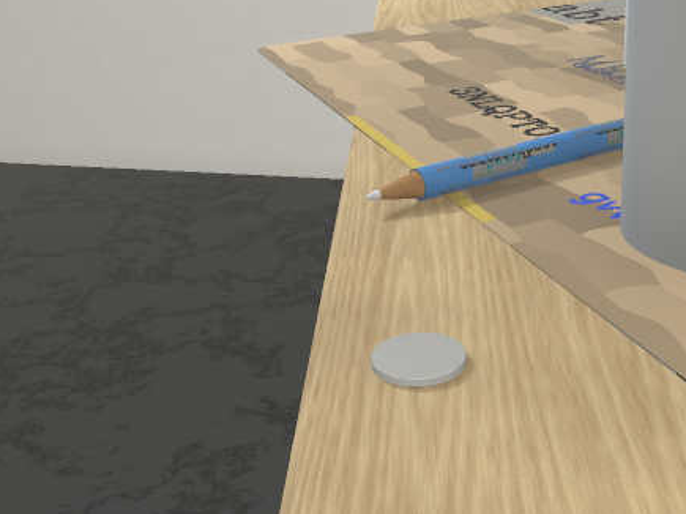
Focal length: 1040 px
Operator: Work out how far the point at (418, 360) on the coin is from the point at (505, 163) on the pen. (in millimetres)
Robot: ~111 millimeters
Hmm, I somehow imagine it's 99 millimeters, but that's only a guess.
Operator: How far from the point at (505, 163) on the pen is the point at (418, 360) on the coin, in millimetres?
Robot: ~111 millimeters
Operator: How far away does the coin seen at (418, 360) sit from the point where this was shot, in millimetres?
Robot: ~215 millimeters
